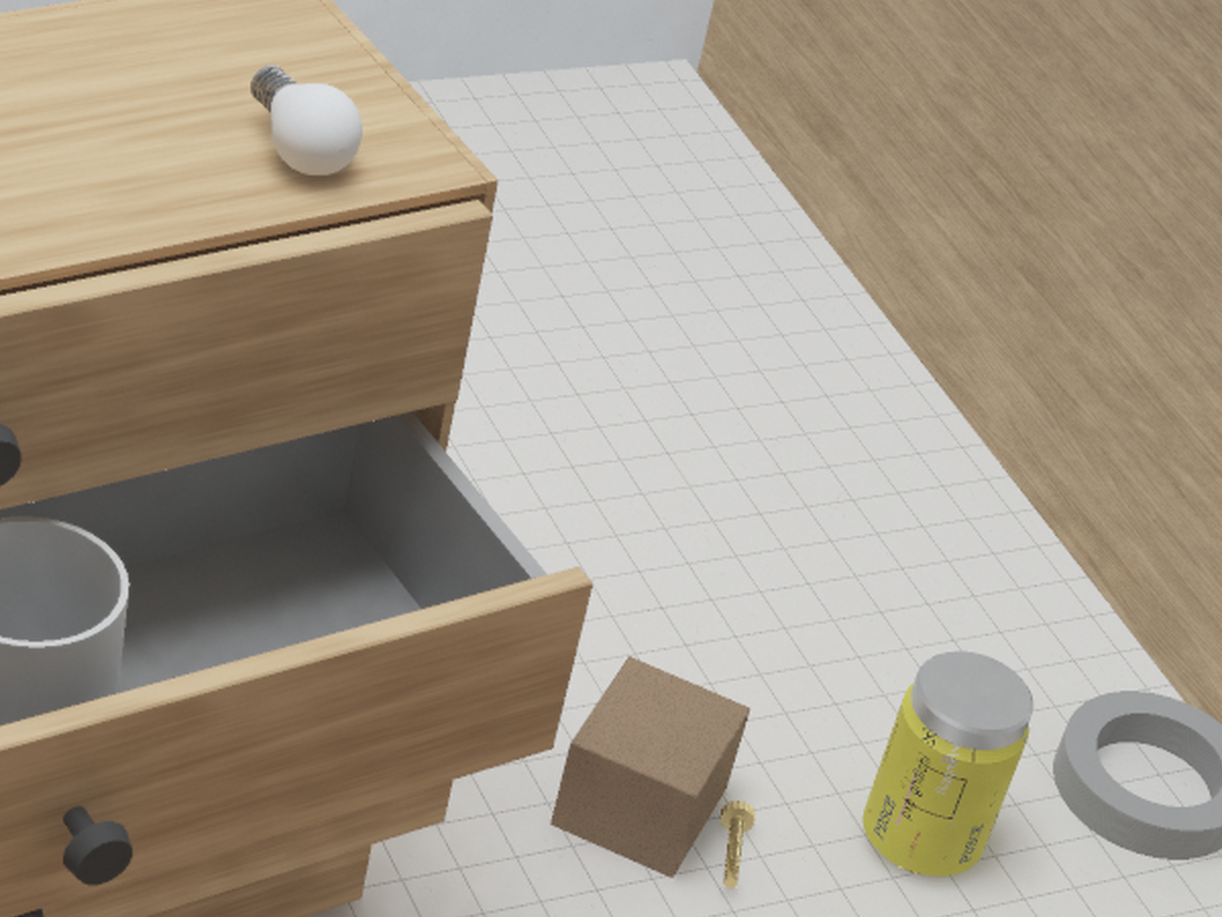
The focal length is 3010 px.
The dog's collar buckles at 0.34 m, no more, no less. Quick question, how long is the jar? Around 0.12 m.
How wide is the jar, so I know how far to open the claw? Around 0.07 m.
